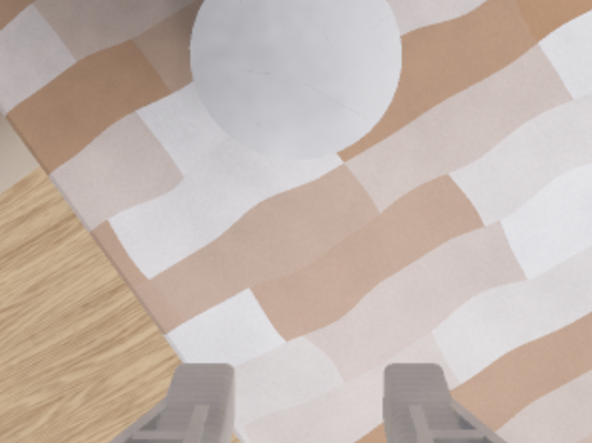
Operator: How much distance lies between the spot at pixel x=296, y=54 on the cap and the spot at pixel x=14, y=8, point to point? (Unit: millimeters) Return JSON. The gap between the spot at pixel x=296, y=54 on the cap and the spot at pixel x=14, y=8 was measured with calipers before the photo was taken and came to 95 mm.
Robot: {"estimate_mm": 95}
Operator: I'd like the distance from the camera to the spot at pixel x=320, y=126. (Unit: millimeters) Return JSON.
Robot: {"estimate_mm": 231}
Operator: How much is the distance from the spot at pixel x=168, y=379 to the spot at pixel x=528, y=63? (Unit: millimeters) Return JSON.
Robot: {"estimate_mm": 1355}
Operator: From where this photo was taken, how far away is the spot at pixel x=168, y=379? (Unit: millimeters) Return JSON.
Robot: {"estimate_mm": 1526}
